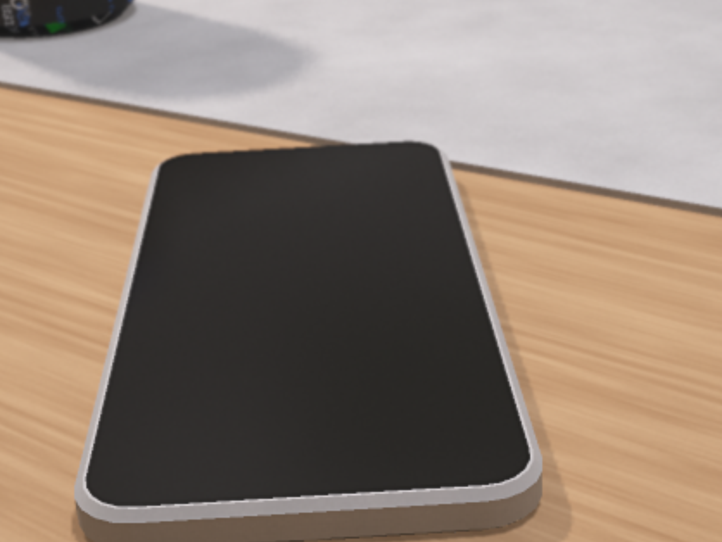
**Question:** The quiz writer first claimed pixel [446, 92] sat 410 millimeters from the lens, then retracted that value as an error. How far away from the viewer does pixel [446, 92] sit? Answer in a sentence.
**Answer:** Measured from the camera, pixel [446, 92] is 376 millimeters away.

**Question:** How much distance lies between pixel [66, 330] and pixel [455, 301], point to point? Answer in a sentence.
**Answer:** The distance from pixel [66, 330] to pixel [455, 301] is 79 millimeters.

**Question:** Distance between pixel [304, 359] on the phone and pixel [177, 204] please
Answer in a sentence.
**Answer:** The distance from pixel [304, 359] on the phone to pixel [177, 204] is 79 millimeters.

